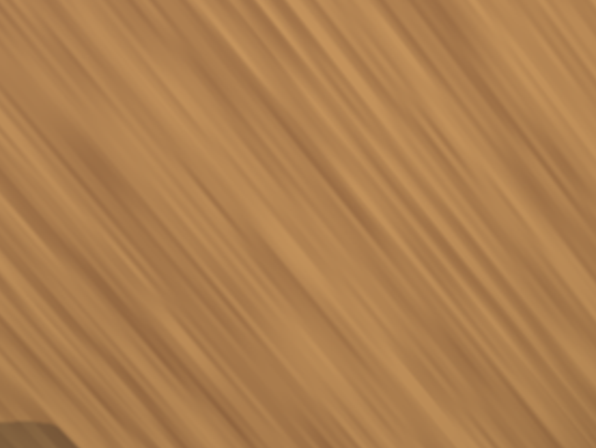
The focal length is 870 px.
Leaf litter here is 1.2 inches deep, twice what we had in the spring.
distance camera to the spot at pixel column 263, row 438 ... 3.9 inches
